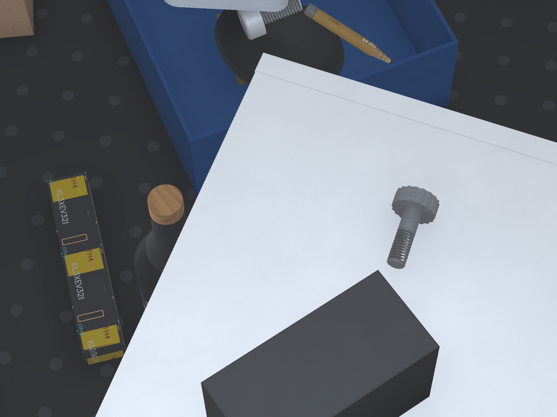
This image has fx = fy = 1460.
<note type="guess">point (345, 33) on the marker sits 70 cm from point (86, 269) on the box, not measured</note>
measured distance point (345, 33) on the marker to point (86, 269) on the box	38 cm
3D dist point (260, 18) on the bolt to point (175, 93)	14 cm
